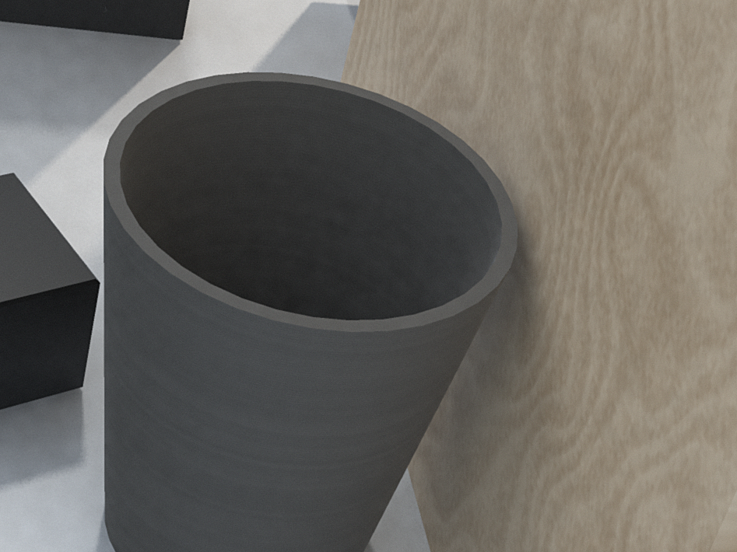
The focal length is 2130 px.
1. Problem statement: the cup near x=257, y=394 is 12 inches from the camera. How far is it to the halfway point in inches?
6 inches
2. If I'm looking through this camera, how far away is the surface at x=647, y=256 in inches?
approx. 11.1 inches
